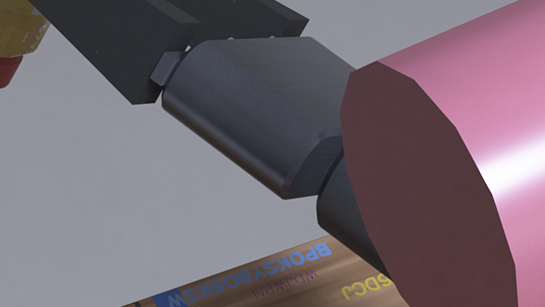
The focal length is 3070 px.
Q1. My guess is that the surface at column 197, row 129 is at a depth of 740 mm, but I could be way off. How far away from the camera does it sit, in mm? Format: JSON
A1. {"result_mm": 1084}

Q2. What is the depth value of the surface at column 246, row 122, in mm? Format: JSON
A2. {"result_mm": 1071}

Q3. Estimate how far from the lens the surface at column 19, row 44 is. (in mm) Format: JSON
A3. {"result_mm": 1165}

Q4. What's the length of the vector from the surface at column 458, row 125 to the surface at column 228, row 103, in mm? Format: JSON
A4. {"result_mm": 298}

